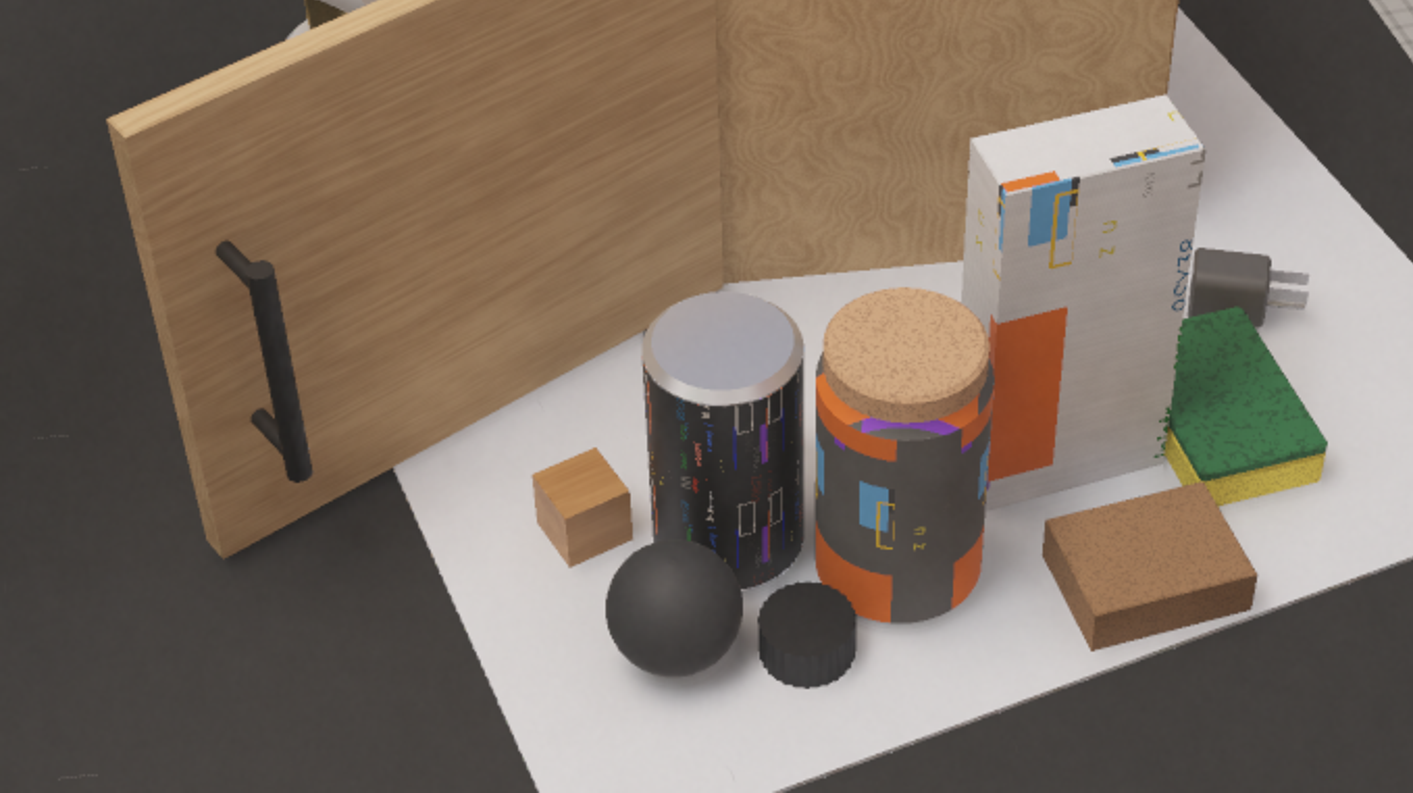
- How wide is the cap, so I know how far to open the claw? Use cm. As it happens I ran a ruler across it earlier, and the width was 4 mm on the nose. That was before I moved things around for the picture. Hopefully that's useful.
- About 4 cm, going by the photo. Is 4 mm a typo?
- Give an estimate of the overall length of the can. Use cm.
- Around 11.3 cm
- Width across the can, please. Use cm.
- Around 6.3 cm
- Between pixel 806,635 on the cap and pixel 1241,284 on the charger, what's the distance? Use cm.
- Around 29.1 cm
